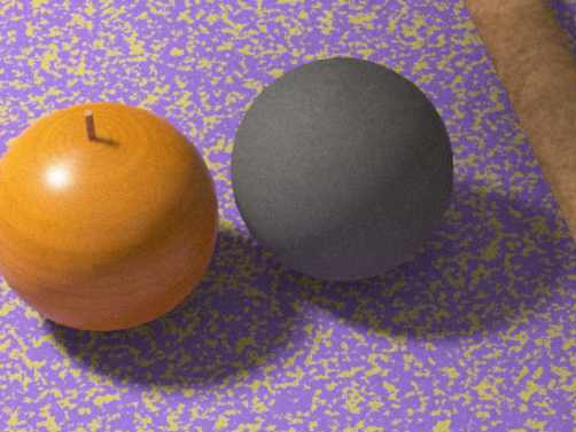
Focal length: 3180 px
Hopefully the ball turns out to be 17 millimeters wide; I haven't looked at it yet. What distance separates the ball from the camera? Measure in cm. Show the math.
Actual size ≈ 6.5 cm
Edge pixels: (231, 169), (452, 169)
Apparent size = 452 - 231 = 221 px
Depth = focal length * actual size / apparent size = 3180 * 6.5 / 221 = 93.5 cm
